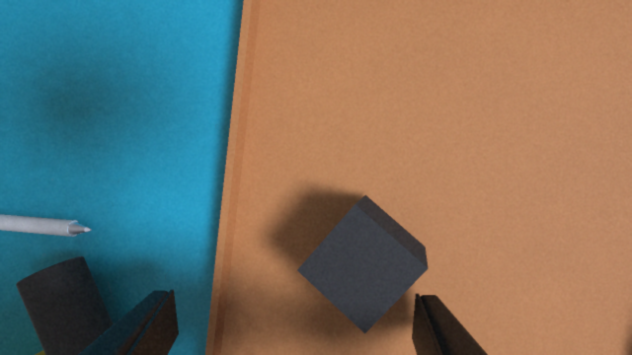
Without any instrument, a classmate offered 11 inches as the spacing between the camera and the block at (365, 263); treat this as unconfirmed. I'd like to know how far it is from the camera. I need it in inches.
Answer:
5 inches
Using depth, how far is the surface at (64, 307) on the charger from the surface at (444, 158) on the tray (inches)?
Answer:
6 inches
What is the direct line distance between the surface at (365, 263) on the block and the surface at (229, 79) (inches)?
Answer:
4 inches
